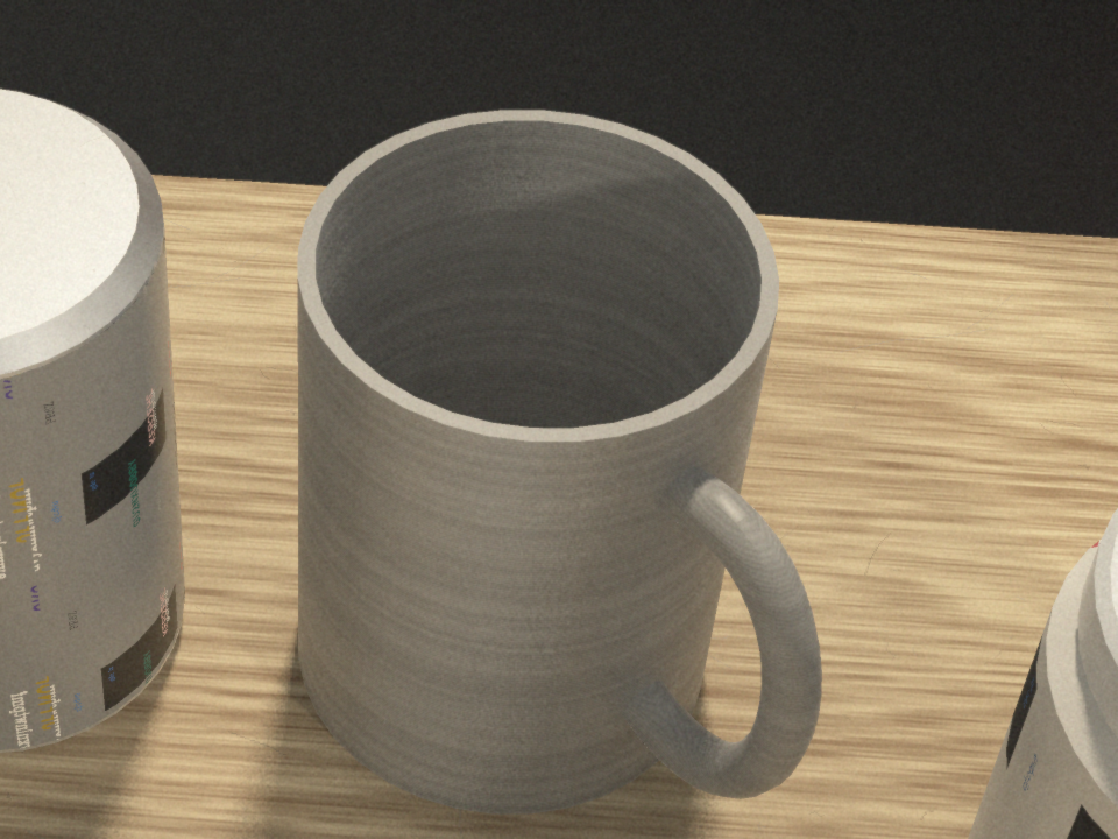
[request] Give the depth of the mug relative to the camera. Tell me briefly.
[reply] The mug sits about 39.9 cm away.
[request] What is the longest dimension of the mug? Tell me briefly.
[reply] I'd put the mug at 13.2 cm.
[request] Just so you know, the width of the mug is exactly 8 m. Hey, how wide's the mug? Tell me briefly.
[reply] It looks closer to 8 cm, so I'd double-check that 8 m.
